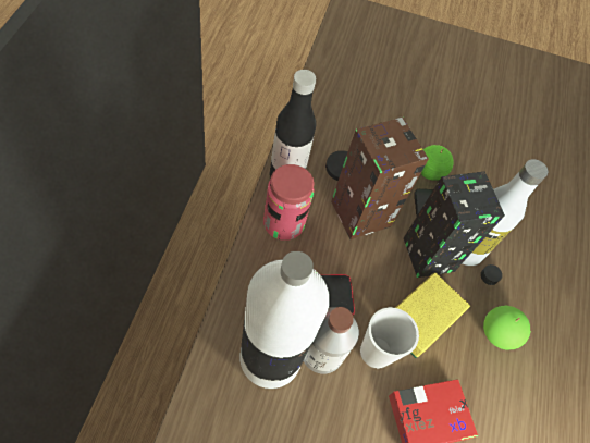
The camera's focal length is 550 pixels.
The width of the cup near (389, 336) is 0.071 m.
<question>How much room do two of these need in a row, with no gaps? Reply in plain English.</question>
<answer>Going by the figure you gave, it's 0.142 m.</answer>
